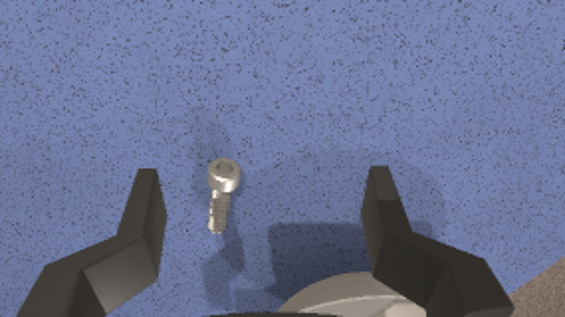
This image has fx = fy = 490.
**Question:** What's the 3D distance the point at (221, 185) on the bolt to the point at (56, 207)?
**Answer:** 10.9cm

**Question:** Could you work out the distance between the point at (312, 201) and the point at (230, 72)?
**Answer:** 9.1cm

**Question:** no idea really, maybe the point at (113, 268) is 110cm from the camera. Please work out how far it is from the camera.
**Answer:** 12cm

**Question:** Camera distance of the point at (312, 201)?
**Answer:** 26cm

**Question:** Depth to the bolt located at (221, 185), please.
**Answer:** 22.7cm

